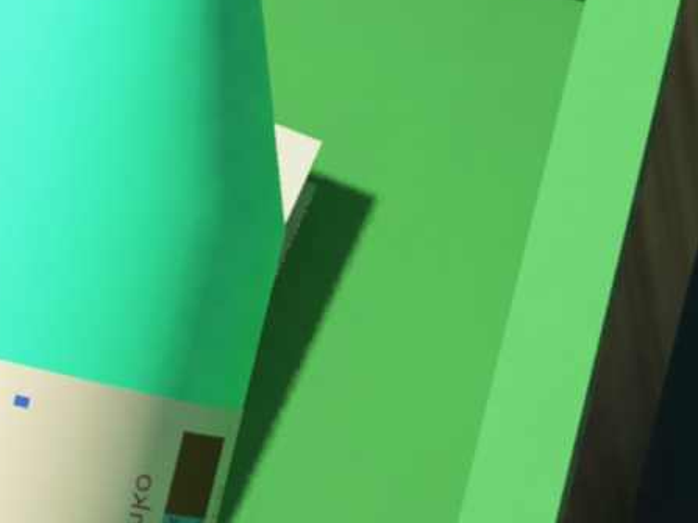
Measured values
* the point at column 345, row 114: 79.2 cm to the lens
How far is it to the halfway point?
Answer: 39.6 cm
